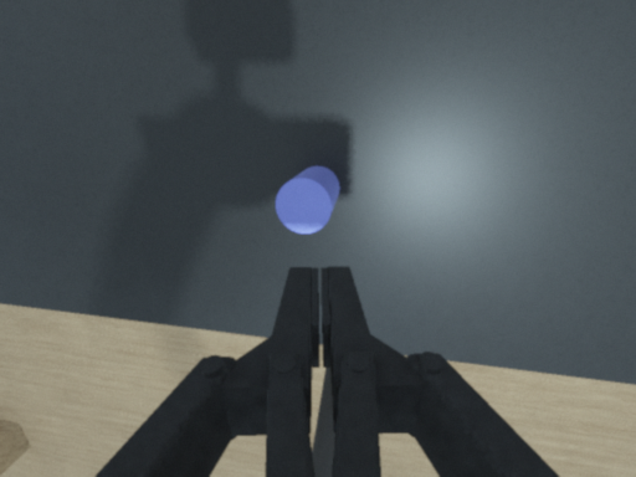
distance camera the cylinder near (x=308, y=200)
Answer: Around 189 millimeters
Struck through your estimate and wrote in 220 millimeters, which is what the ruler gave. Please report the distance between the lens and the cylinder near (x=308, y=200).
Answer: 220 millimeters
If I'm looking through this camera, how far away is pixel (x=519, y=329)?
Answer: Around 314 millimeters
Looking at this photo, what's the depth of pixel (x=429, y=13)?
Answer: Around 227 millimeters
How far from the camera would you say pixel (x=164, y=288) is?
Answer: Around 370 millimeters
